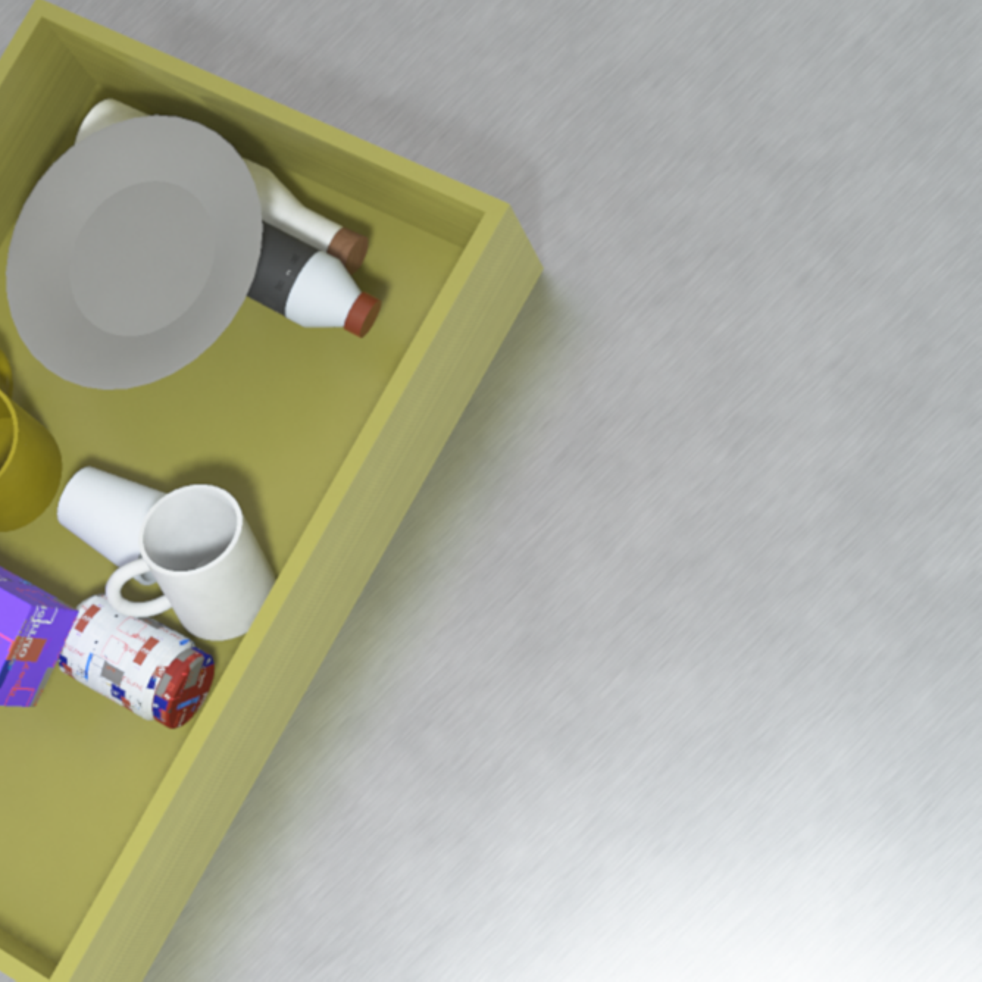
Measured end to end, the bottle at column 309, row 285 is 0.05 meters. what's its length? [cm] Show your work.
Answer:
Real size ≈ 5.0 cm (from the question)
Answer: 5.0 cm
